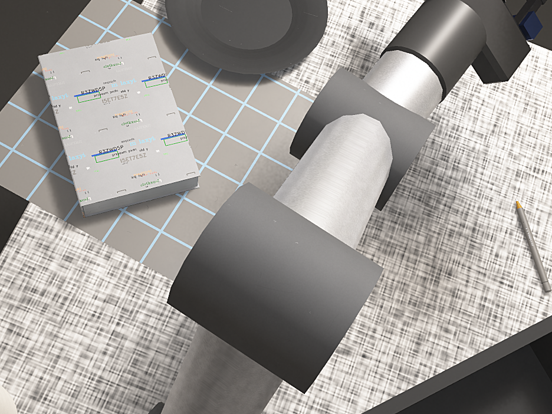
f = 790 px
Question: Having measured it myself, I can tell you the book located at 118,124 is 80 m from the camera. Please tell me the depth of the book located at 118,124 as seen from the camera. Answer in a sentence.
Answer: It looks closer to 80.3 centimetres, so I'd double-check that 80 m.

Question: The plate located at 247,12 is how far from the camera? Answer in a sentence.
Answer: That's 90.8 centimetres.

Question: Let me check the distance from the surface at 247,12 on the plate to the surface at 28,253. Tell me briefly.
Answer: Just about 36.8 centimetres.

